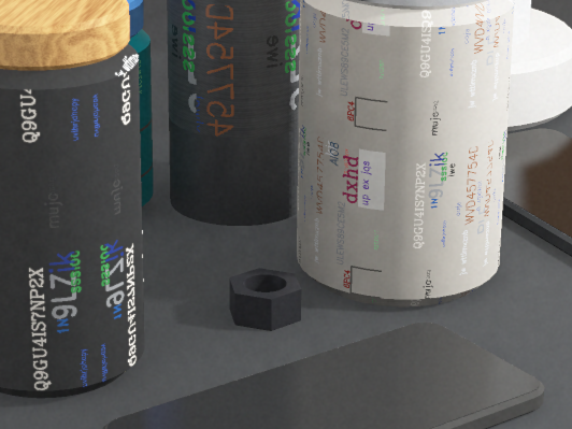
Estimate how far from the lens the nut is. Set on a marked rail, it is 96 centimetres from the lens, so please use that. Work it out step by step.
Distance from the camera ≈ 96.0 cm (your figure)
No estimate is needed, so the answer is 96.0 cm.
